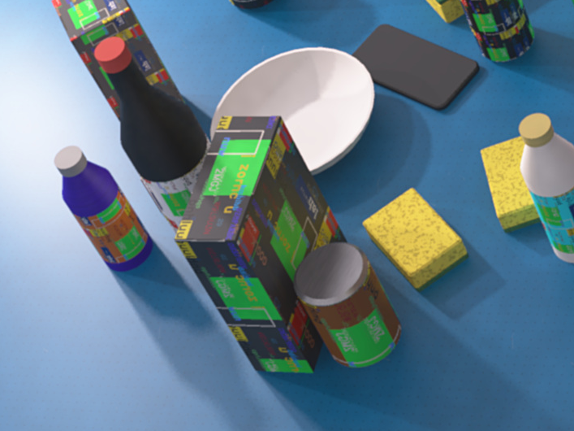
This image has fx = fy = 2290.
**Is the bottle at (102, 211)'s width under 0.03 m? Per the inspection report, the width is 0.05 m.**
Nope.

